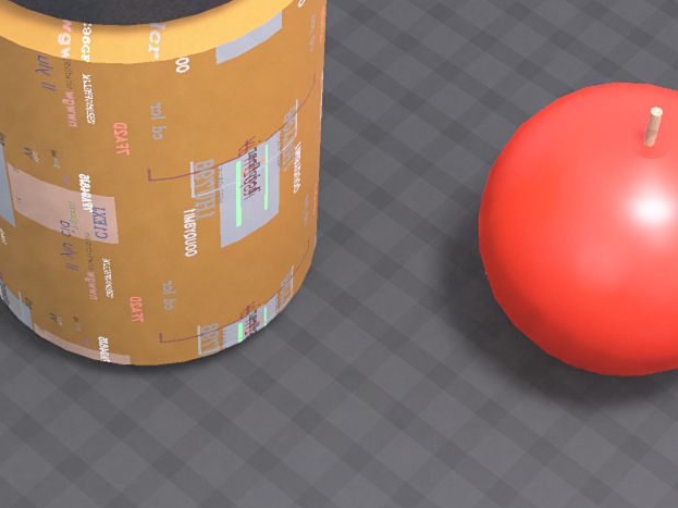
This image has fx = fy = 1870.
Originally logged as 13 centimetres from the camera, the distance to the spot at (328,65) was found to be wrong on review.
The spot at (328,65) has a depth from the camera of 50.9 centimetres.
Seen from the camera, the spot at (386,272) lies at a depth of 46.8 centimetres.
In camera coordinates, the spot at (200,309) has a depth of 42.8 centimetres.
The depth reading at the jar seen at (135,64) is 35.8 centimetres.
